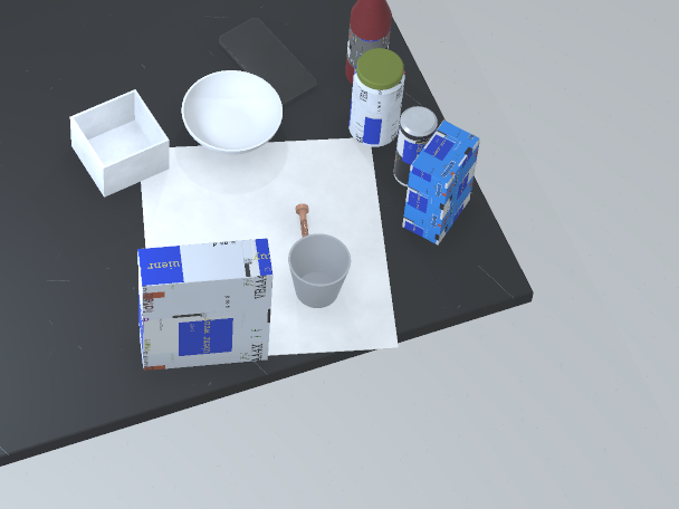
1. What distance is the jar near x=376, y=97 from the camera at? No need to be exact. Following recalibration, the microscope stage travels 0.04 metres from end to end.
Approx. 3.6 metres
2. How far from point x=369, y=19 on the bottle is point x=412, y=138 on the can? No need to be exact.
Approx. 0.2 metres
